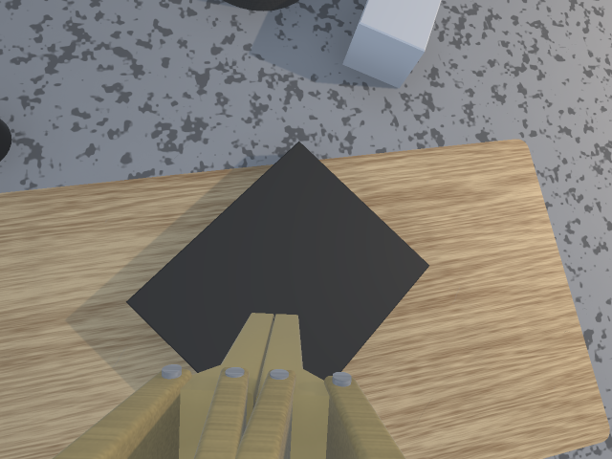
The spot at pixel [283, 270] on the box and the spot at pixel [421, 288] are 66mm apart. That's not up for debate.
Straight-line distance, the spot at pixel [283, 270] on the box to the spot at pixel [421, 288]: 66mm.
